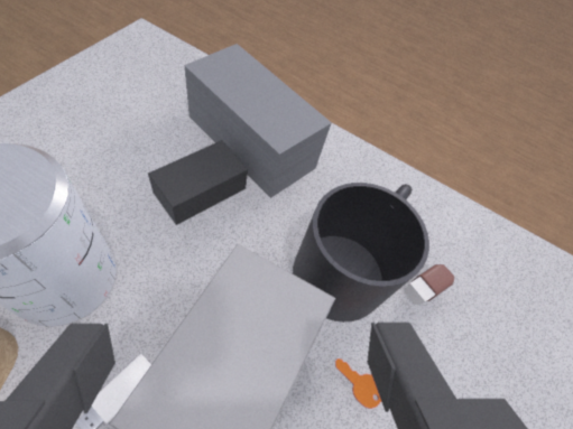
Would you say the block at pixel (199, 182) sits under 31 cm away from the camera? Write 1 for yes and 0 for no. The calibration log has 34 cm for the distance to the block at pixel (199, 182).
0.
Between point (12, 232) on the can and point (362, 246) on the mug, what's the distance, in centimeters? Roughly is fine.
29 cm.
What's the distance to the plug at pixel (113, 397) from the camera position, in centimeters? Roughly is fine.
25 cm.
